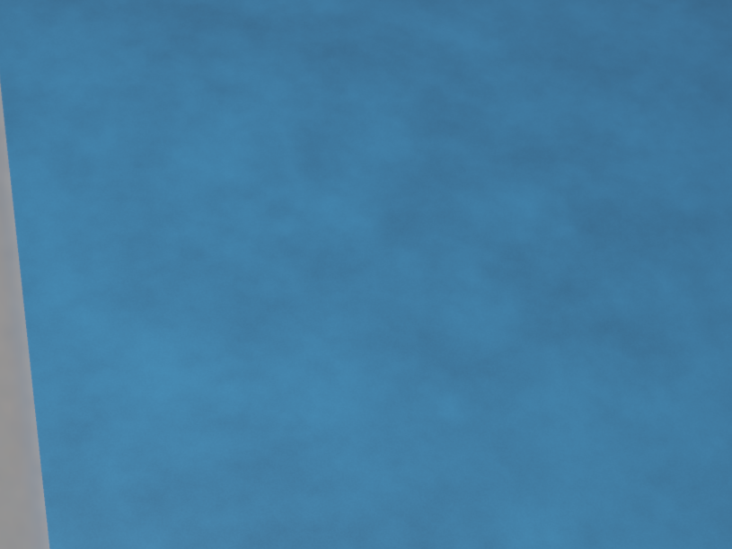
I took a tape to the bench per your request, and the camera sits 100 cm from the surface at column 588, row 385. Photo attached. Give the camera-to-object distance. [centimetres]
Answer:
100 centimetres
